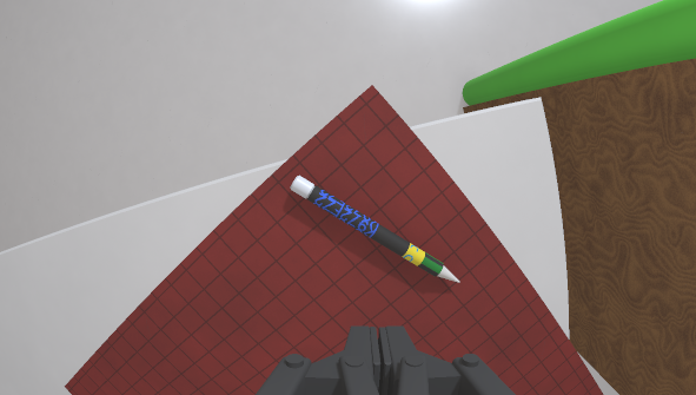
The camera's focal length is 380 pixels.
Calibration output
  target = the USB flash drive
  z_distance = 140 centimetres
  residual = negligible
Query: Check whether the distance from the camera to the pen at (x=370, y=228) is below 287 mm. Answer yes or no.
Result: yes
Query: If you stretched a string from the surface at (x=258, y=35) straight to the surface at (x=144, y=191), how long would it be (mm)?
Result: around 620 mm
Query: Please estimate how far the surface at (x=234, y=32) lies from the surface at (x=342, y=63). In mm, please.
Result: around 346 mm
